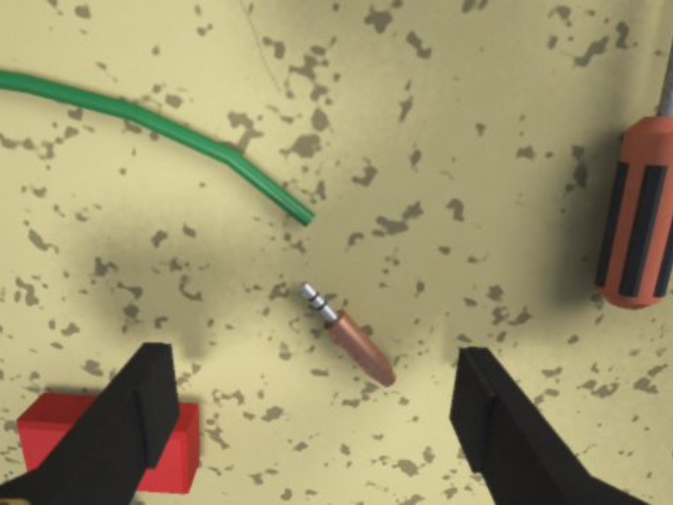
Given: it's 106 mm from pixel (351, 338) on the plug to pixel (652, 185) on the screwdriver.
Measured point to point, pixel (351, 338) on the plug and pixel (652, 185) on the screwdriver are 106 mm apart.
